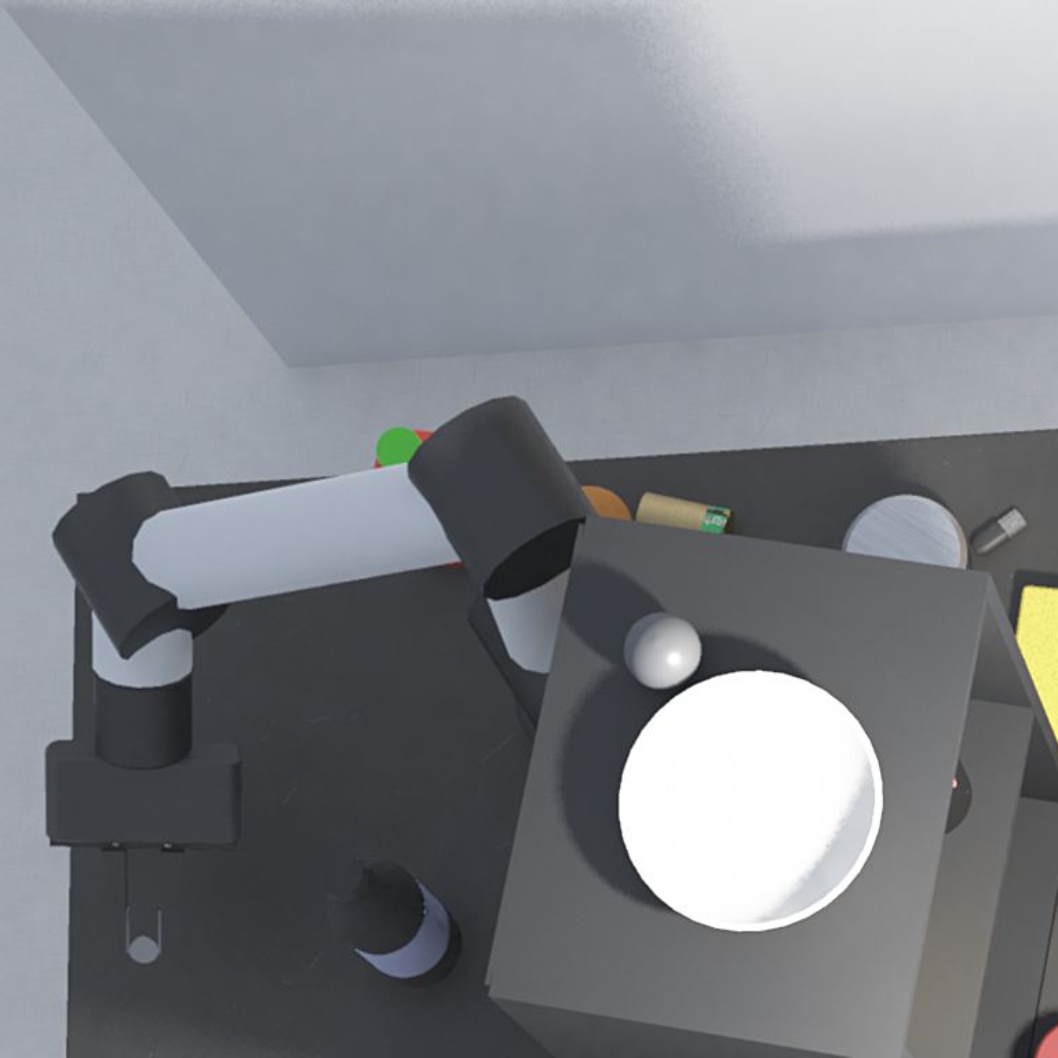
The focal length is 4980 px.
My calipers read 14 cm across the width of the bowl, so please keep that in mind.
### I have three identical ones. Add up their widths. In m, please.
That would be 0.42 meters.

